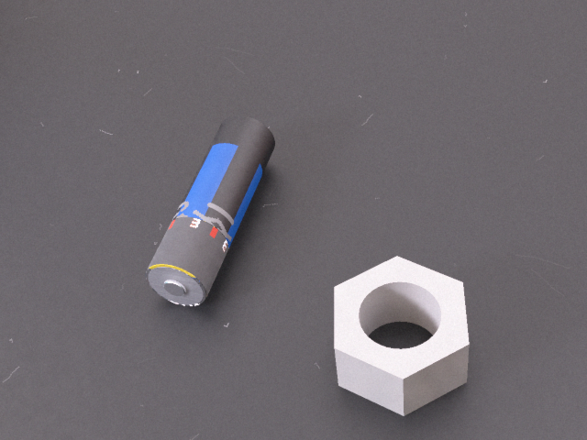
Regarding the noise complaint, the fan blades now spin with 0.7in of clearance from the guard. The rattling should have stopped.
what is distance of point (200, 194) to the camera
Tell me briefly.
The depth at point (200, 194) is 13.7in.
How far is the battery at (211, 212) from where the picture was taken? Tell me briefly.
The depth of the battery at (211, 212) is 13.5in.
